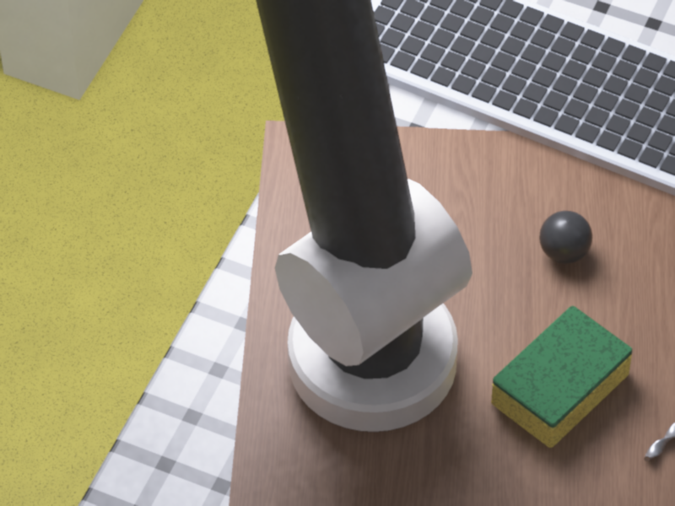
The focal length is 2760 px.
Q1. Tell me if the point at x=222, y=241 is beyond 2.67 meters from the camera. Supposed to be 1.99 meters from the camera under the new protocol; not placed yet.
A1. yes

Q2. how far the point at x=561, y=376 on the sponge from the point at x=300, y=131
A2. around 0.32 meters

